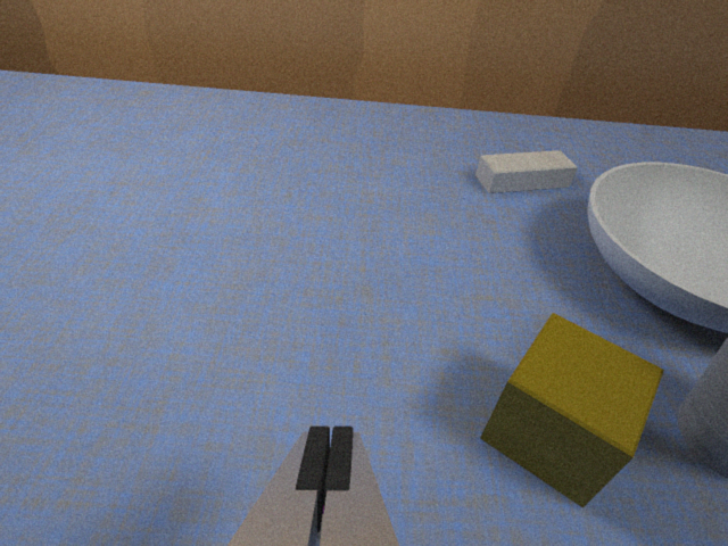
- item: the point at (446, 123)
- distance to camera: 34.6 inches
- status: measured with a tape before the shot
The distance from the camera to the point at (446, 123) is 34.6 inches.
